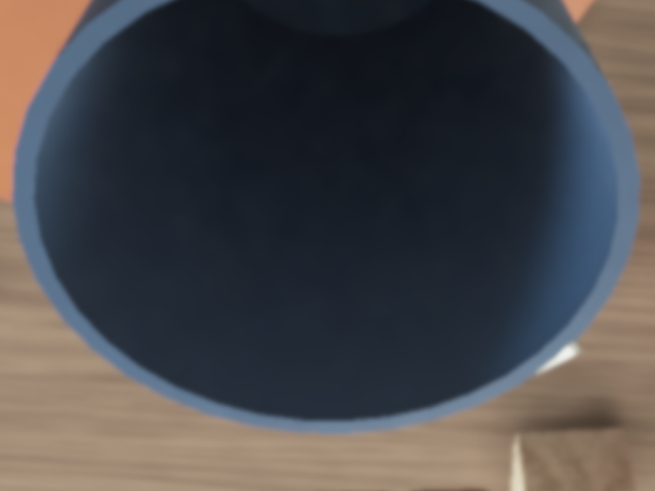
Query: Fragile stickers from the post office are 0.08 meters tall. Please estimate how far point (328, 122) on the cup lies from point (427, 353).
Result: 0.064 meters
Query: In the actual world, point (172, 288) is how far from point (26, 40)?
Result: 0.095 meters
